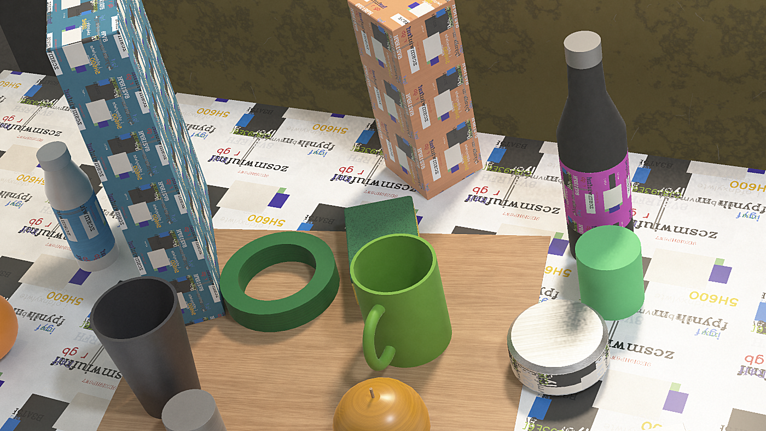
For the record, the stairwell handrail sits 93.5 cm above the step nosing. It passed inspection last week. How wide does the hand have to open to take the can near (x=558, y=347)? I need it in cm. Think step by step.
Depth: about 108.9 cm
Edge pixels: (509, 352), (608, 342)
Apparent size = sqrt((608 - 509)^2 + (352 - 342)^2) = 100 px
Focal length: about 1310 px
True size = depth * apparent size / focal length = 108.9 * 100 / 1310 = 8.3 cm
